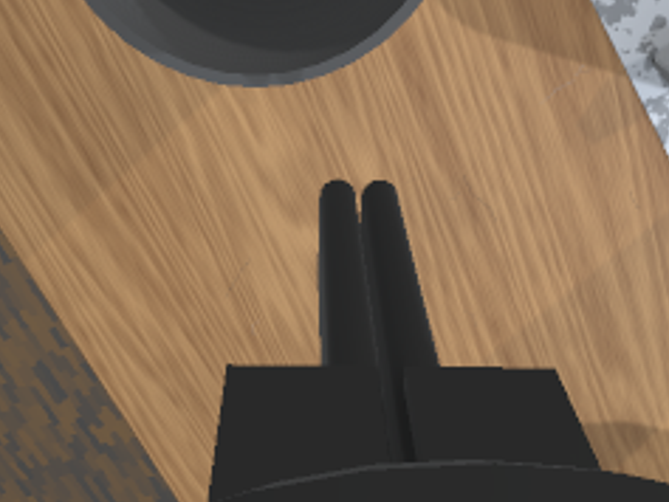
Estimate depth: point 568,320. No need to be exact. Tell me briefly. About 33 centimeters from the camera.
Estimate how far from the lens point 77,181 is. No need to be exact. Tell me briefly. 29 centimeters, roughly.
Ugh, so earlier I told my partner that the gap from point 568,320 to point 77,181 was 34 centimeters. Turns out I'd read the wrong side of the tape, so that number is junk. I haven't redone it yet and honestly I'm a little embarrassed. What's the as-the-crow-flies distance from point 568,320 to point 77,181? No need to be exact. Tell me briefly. My estimate is 22 centimeters.
